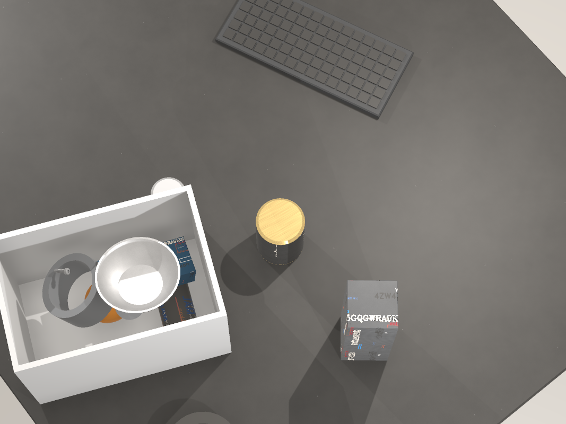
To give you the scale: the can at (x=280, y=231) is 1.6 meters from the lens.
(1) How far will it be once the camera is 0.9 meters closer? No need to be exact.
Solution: 0.7 meters
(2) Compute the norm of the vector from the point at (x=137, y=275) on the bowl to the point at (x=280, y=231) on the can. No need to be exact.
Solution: 0.2 meters
